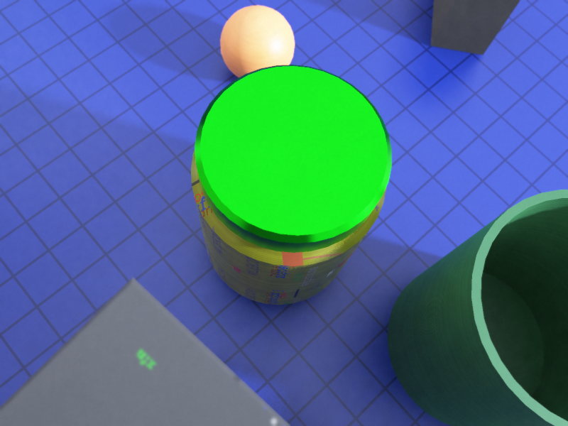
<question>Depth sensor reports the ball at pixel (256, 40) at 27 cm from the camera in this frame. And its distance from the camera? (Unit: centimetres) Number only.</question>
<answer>27</answer>
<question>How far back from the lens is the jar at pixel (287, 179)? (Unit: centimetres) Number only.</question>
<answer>17.5</answer>
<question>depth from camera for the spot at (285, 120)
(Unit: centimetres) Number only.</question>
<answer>18.2</answer>
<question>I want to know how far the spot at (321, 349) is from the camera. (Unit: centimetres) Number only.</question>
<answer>25.7</answer>
